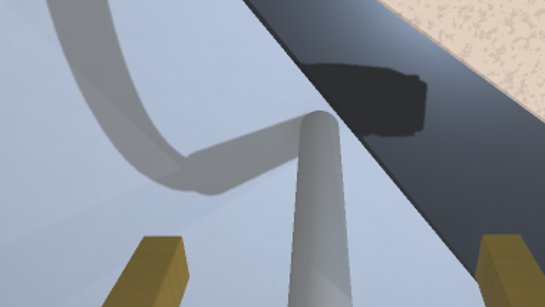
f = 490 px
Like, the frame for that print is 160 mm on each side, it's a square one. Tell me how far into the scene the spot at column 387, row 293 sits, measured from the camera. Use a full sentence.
The spot at column 387, row 293 is at a depth of 1401 mm.
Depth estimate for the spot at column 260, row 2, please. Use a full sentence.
The distance between the lens and the spot at column 260, row 2 is 131 mm.
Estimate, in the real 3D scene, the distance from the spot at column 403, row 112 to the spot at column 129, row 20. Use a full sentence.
The segment joining the spot at column 403, row 112 and the spot at column 129, row 20 has a length of 1000 mm.
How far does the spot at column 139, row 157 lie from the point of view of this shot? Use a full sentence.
In camera coordinates, the spot at column 139, row 157 has a depth of 1224 mm.
